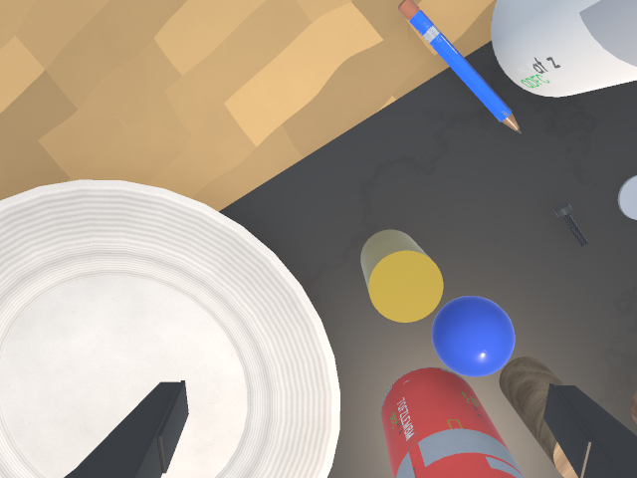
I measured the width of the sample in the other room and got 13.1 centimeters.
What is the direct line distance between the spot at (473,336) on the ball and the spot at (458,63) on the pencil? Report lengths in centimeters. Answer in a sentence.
Measured point to point, the spot at (473,336) on the ball and the spot at (458,63) on the pencil are 13 centimeters apart.
